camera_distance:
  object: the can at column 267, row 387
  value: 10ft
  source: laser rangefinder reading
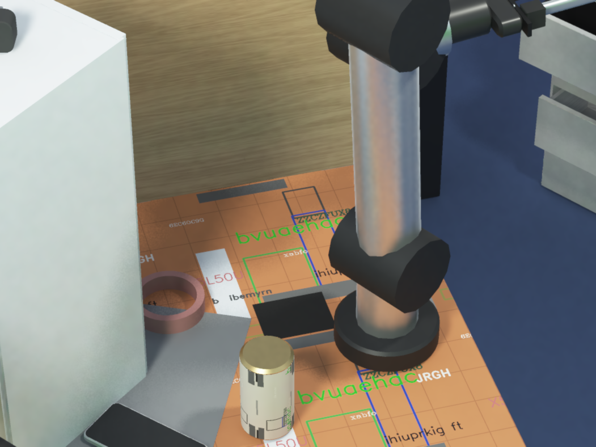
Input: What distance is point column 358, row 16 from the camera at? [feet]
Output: 9.2
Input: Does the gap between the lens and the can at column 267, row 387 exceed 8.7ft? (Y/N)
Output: Y
